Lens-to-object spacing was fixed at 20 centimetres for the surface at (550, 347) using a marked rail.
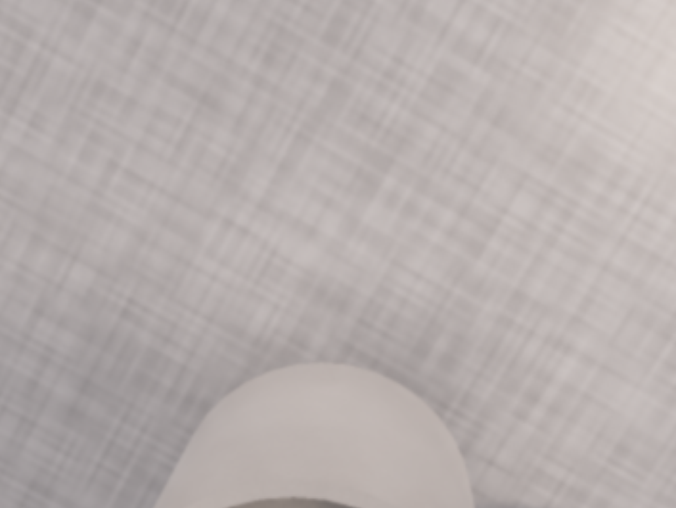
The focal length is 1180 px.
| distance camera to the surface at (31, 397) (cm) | 20.6 |
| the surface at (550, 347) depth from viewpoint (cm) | 20 |
